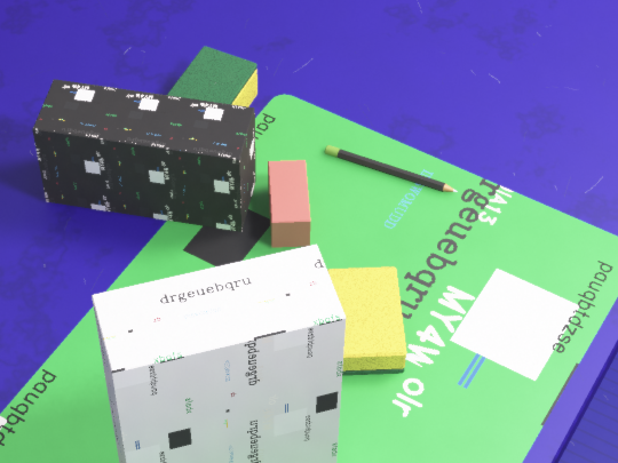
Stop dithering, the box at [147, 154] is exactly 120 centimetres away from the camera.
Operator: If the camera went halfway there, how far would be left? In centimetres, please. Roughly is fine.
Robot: It works out to 60 centimetres.
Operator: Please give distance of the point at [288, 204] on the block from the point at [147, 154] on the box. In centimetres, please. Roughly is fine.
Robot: Measured point to point, the point at [288, 204] on the block and the point at [147, 154] on the box are 13 centimetres apart.
